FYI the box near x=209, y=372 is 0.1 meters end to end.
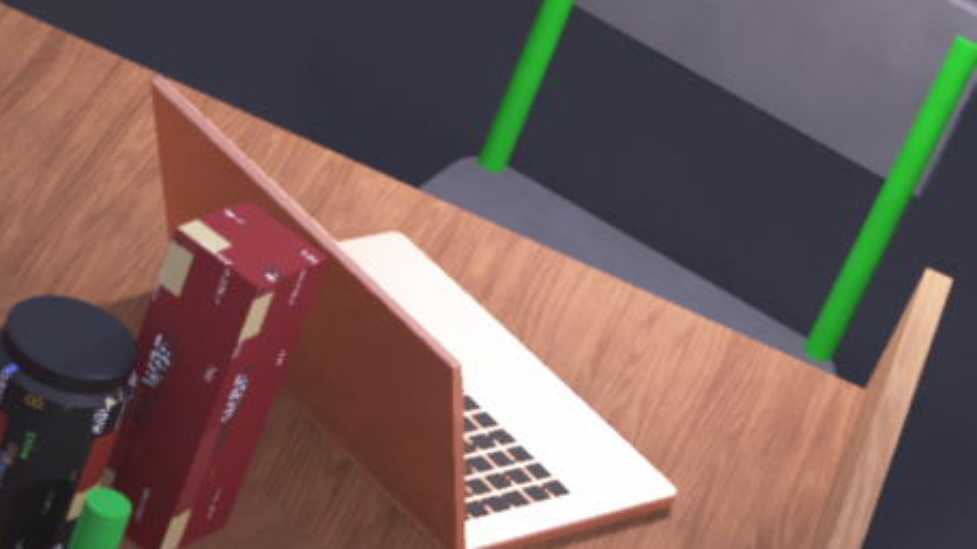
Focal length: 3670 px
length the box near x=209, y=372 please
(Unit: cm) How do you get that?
Physical span: about 10.0 cm (given)
No estimate is needed, so the answer is 10.0 cm.
